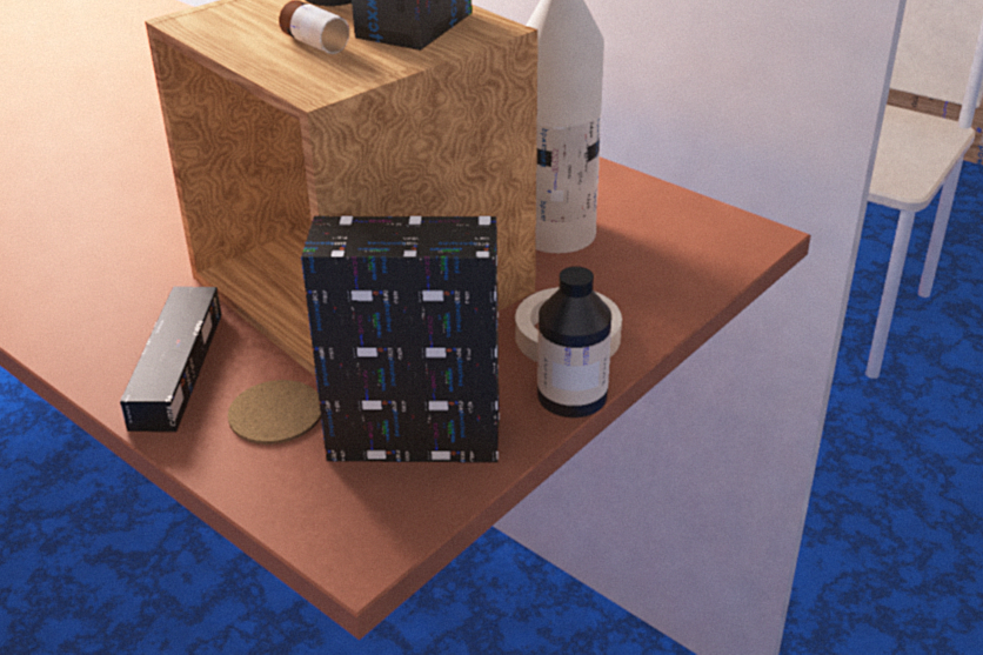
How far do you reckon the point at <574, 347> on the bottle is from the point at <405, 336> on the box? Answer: around 0.16 m
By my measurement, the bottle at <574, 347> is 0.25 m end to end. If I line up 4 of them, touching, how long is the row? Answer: 1 m
